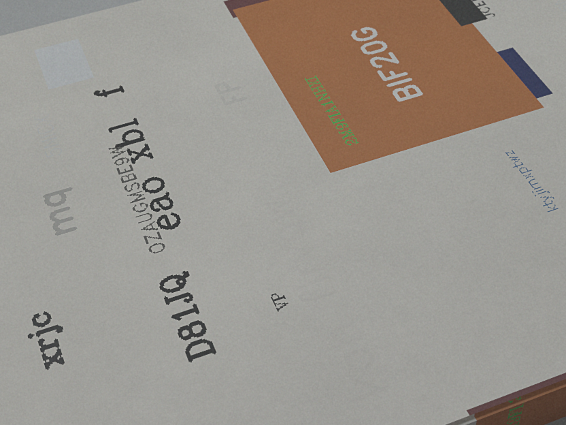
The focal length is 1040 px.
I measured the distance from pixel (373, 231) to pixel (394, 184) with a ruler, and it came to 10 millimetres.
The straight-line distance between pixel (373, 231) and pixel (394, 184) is 10 millimetres.
